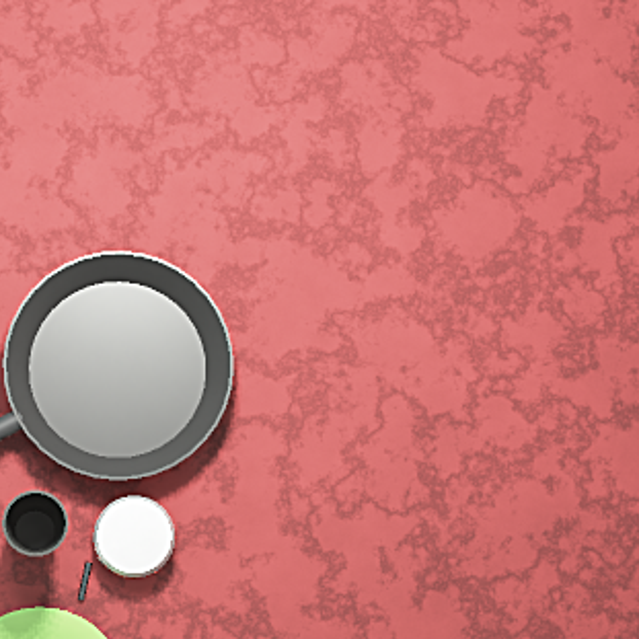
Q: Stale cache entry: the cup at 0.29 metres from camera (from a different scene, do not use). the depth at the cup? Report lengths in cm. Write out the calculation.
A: True size ≈ 6.6 cm
Edge pixels: (3, 523), (66, 523)
Size in the image = 66 - 3 = 63 px
Focal length ≈ 4400 px
Depth = focal length × true size / size in the image = 4400 × 6.6 / 63 = 461.0 cm
